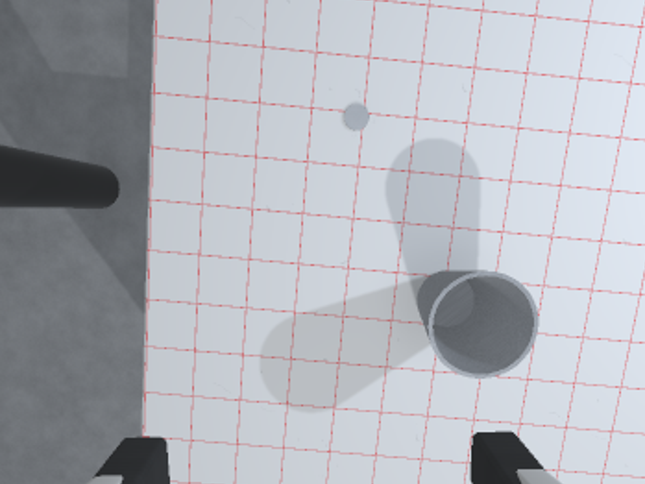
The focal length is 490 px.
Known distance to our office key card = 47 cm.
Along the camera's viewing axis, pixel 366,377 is 41 cm out.
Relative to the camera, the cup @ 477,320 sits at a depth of 38.6 cm.
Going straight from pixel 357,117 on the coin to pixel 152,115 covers 16.2 cm.
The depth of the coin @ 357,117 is 39.6 cm.
